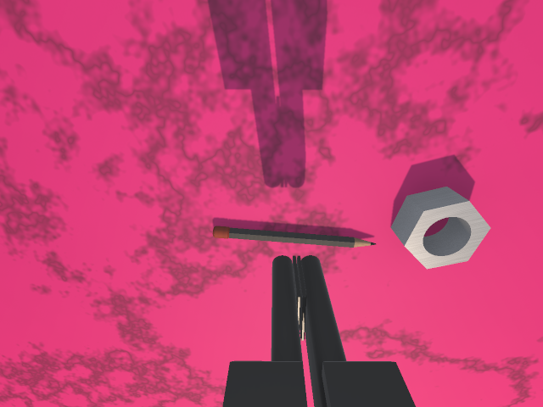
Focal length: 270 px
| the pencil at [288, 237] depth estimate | 16 cm |
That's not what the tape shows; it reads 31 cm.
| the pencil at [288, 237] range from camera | 31 cm |
